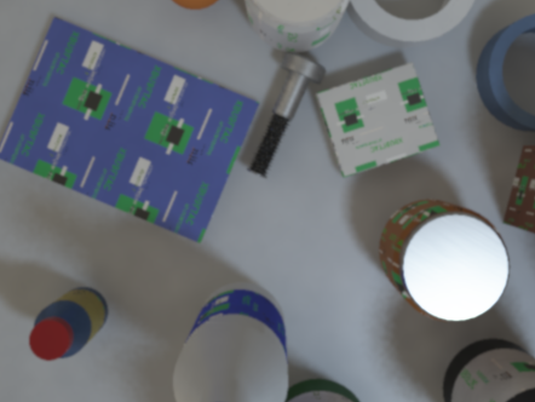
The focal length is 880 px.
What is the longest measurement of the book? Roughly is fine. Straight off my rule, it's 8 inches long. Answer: 8 inches
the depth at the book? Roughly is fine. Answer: 32 inches
